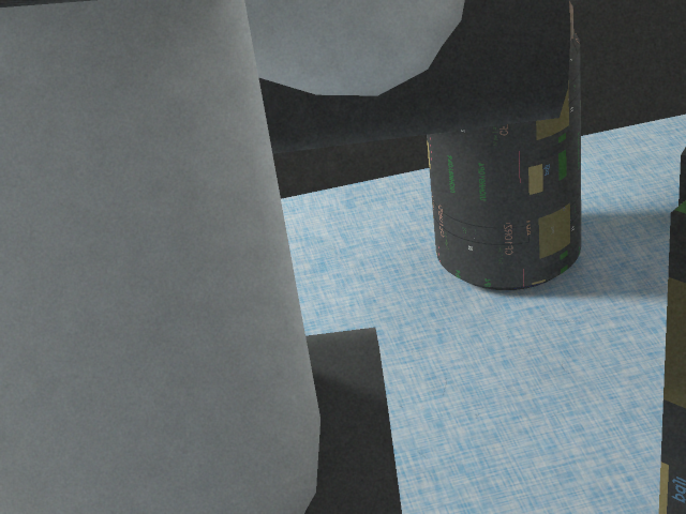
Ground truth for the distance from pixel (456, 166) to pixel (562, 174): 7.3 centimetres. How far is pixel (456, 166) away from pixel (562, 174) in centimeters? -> 7.3 cm.
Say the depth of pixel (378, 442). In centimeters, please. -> Roughly 40.5 cm.
